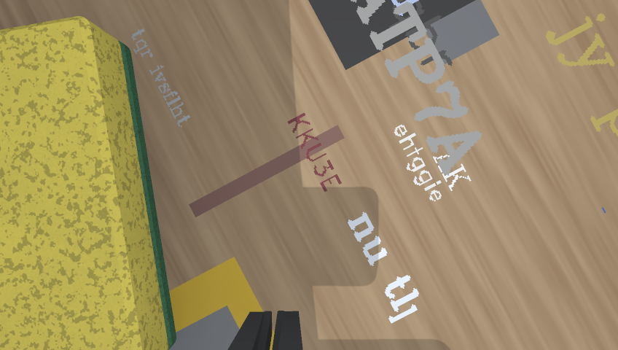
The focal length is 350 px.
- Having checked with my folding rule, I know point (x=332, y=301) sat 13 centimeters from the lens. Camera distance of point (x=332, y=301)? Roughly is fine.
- 13 centimeters
